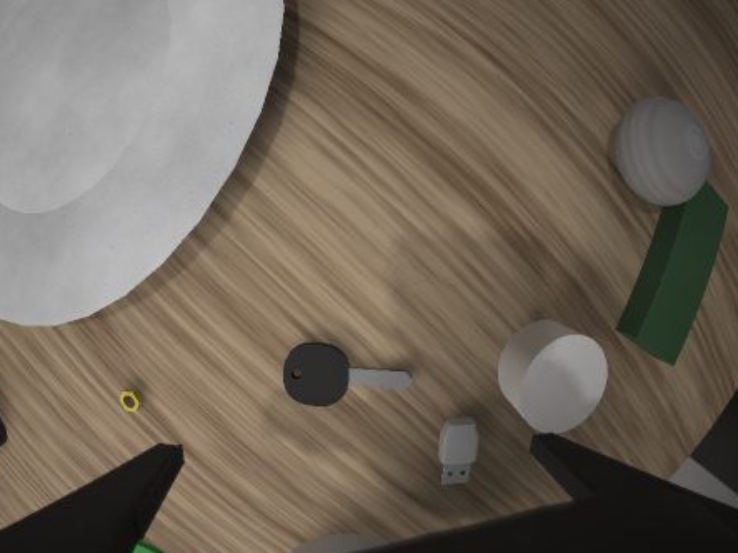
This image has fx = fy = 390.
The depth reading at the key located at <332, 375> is 14.3 cm.
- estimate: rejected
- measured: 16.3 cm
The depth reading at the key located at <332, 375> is 16.3 cm.
